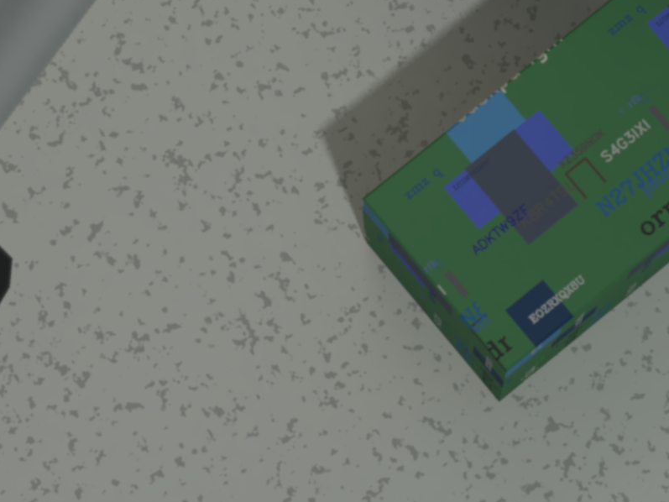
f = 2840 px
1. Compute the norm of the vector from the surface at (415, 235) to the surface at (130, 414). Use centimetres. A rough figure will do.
13
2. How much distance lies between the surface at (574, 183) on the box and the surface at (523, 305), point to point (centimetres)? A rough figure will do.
4
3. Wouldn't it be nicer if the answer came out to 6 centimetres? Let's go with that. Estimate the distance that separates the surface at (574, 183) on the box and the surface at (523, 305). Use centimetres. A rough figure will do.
4
